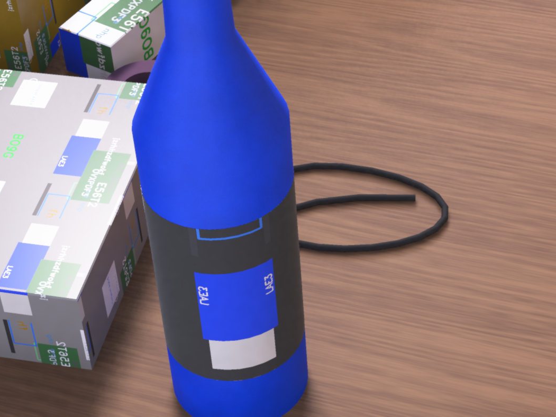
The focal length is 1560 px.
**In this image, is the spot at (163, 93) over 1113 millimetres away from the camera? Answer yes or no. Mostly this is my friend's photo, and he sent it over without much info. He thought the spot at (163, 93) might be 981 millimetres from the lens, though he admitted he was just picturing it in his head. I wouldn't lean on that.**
No.

